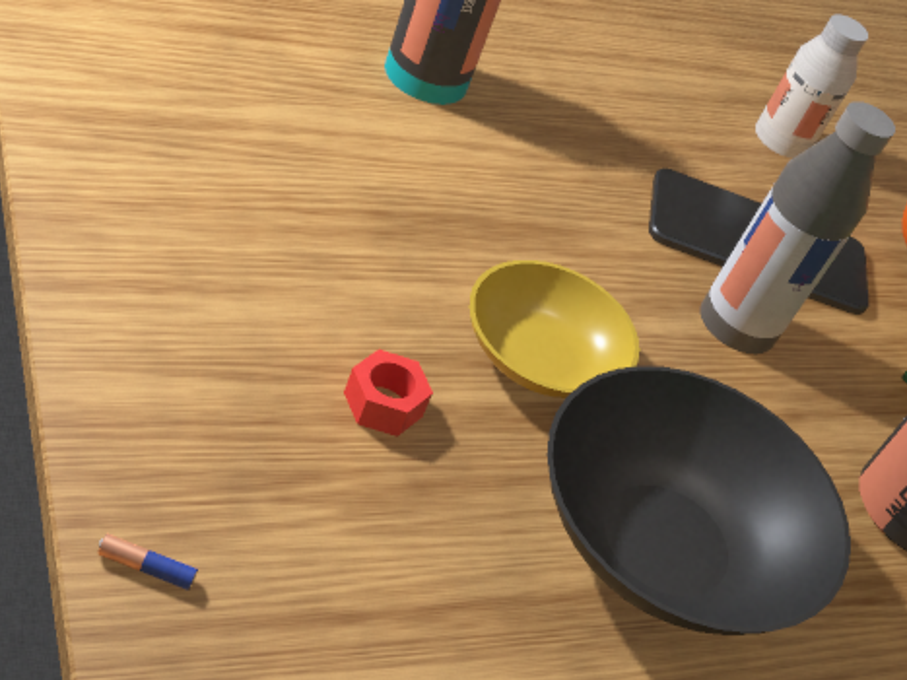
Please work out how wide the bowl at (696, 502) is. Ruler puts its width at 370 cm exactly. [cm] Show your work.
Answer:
370 cm can't be right, so I'll go by the picture.
Depth ~ 70.0 cm
Edges: (579, 386), (809, 616)
Apparent size = sqrt((809 - 579)**2 + (616 - 386)**2) = 325 px
Focal length ~ 1360 px
Actual size = depth * apparent size / focal length = 70.0 * 325 / 1360 = 16.7 cm
